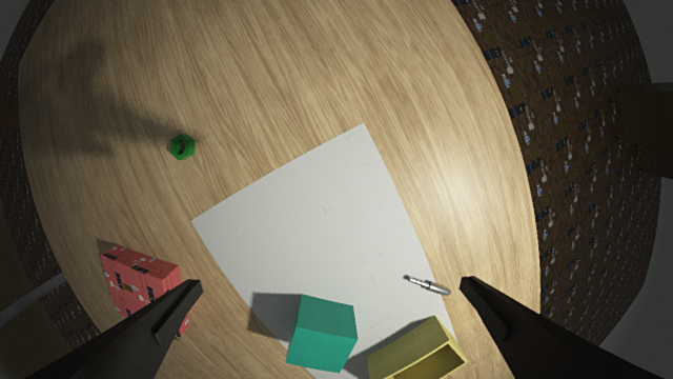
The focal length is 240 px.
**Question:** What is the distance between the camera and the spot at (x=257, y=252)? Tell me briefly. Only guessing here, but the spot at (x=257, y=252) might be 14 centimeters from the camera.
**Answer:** 25.6 centimeters.

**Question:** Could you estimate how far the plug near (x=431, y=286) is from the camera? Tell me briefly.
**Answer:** I'd say 25.8 centimeters.

